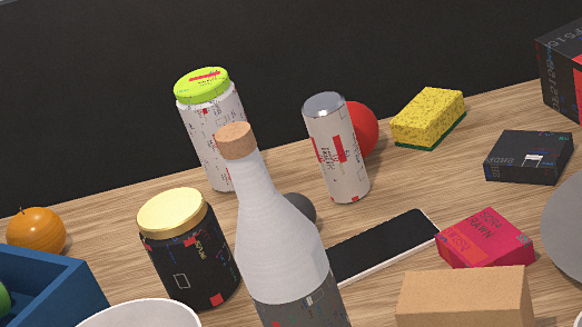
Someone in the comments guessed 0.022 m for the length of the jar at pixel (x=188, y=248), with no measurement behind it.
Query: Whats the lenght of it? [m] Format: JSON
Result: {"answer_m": 0.139}
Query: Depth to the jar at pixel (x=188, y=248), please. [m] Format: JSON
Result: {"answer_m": 1.018}
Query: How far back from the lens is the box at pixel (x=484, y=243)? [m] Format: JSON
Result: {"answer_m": 0.995}
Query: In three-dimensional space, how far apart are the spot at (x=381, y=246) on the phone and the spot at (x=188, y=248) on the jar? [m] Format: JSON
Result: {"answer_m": 0.217}
